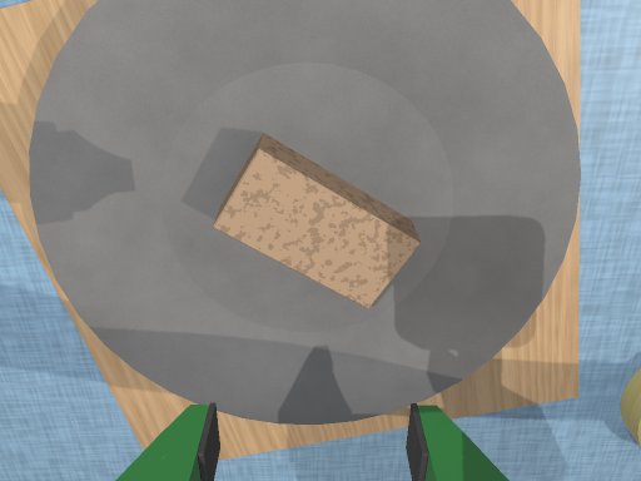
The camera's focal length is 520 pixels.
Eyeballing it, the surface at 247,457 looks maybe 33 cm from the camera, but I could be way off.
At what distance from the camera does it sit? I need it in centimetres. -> 34 cm
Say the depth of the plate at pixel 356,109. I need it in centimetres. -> 23.1 cm
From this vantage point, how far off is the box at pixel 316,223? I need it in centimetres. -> 22.8 cm
